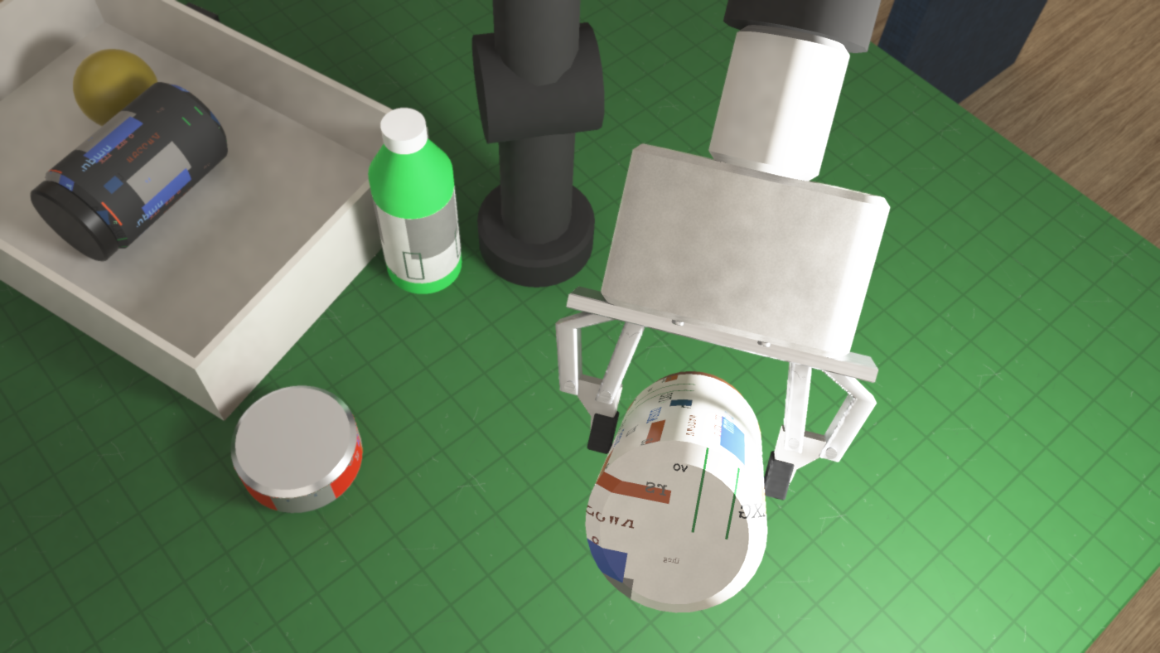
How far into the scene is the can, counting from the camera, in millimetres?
About 683 millimetres

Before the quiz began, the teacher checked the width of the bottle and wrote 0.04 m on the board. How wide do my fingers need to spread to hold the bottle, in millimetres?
40 millimetres

